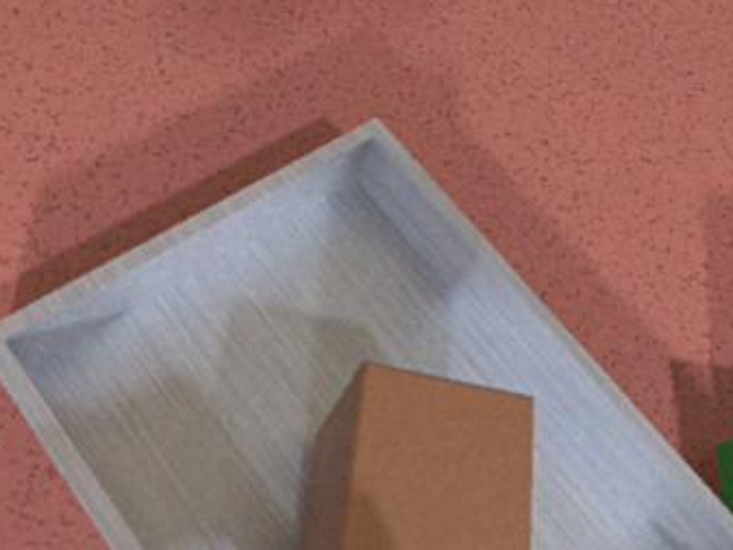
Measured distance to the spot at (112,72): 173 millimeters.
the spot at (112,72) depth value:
173 millimeters
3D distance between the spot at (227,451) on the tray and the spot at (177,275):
35 millimeters
